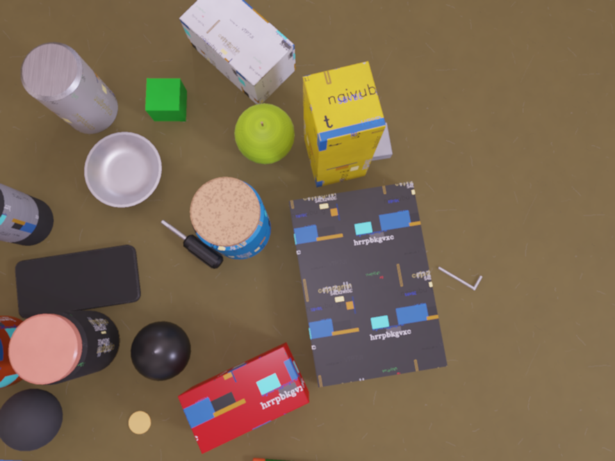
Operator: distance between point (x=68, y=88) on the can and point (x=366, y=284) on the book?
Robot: 39 centimeters
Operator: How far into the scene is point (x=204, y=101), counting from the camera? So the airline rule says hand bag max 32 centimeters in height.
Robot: 72 centimeters
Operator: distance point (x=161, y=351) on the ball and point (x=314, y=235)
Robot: 21 centimeters
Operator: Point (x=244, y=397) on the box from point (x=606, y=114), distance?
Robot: 56 centimeters
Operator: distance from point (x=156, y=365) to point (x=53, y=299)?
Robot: 17 centimeters
